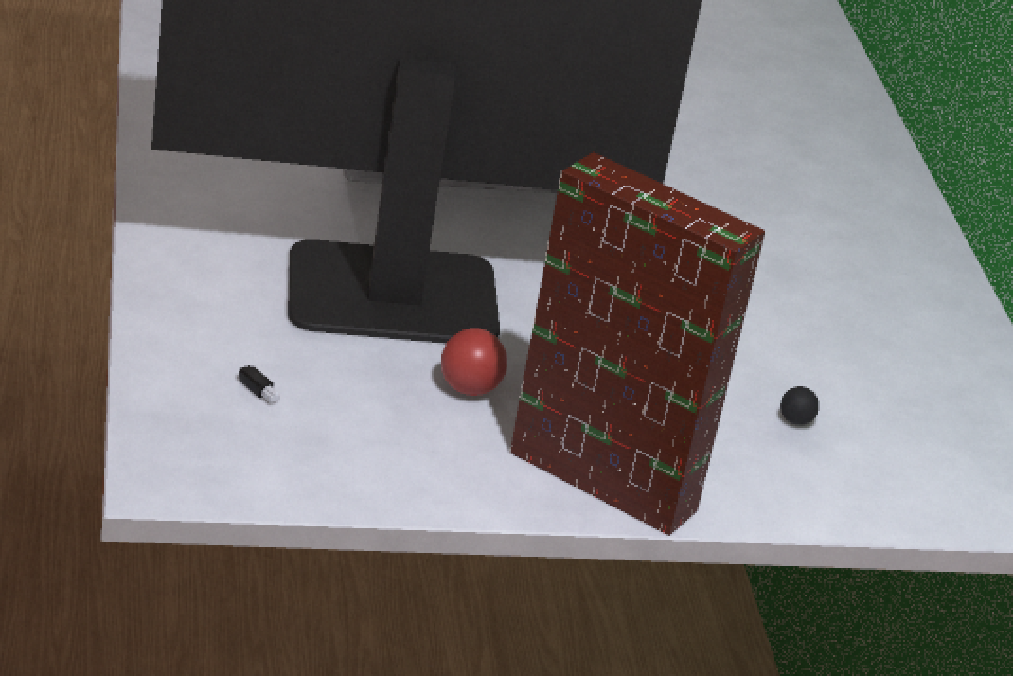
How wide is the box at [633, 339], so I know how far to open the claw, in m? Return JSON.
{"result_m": 0.19}
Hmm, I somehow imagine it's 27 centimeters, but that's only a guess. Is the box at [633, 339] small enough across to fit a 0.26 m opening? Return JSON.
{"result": true}
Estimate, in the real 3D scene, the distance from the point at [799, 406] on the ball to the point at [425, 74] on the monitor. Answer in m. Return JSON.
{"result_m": 0.5}
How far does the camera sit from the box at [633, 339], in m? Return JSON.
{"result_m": 2.11}
